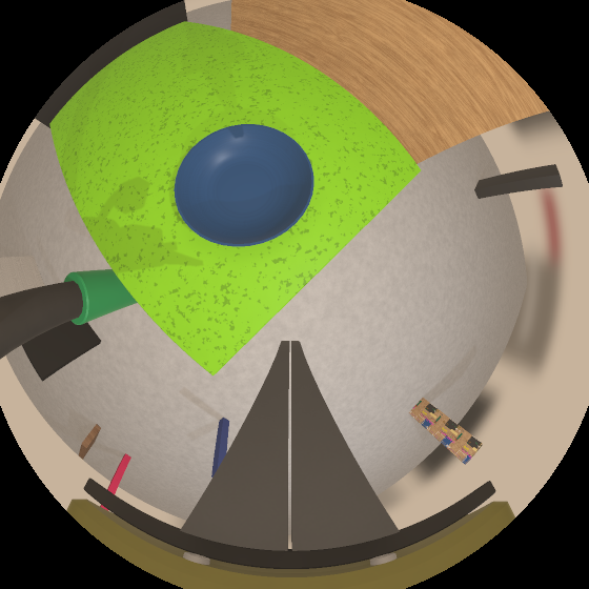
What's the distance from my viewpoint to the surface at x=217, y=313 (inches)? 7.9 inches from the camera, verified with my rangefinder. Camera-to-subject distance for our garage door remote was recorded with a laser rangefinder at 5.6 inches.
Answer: The depth is 7.9 inches.
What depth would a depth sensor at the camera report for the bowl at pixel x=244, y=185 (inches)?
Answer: 7.2 inches.
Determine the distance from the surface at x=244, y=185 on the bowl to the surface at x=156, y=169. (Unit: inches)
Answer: Straight line: 4.7 inches.
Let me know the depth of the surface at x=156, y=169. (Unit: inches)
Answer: The camera is 6.3 inches from the surface at x=156, y=169.
